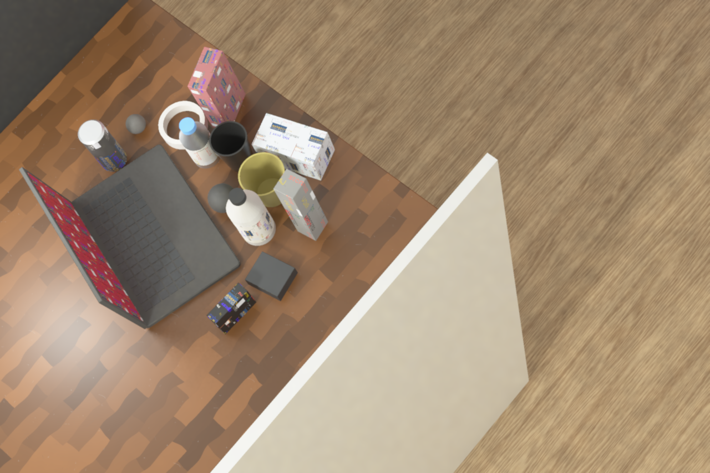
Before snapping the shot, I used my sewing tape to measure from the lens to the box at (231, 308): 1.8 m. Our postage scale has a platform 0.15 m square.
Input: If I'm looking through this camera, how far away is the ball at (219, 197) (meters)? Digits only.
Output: 1.88
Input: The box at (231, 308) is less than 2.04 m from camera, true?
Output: Yes.
